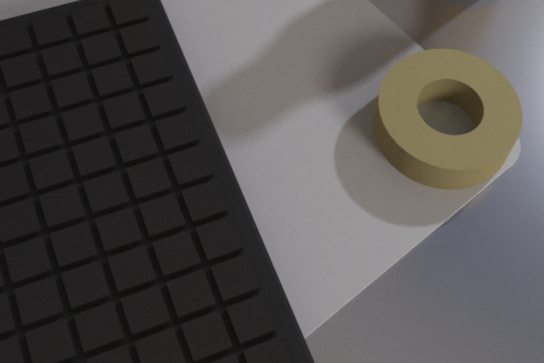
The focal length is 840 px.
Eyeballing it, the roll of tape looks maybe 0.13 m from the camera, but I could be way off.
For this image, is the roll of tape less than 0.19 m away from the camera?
No
